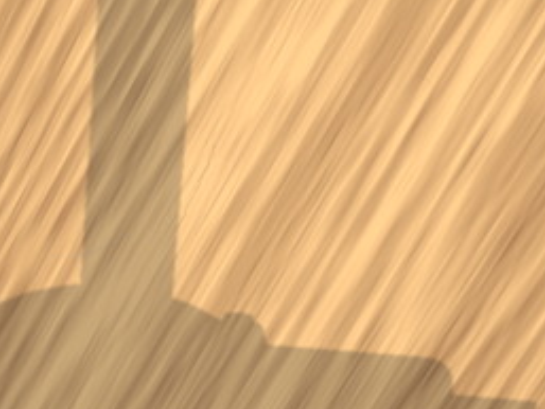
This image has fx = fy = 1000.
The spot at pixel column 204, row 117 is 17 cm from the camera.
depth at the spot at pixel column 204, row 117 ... 17 cm.
